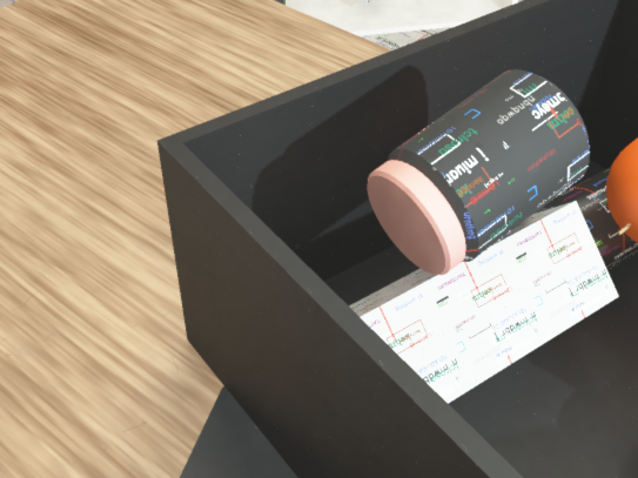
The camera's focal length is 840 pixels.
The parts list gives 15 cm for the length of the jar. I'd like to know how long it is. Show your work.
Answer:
Actual size ≈ 15.0 cm (given)
Answer: 15.0 cm
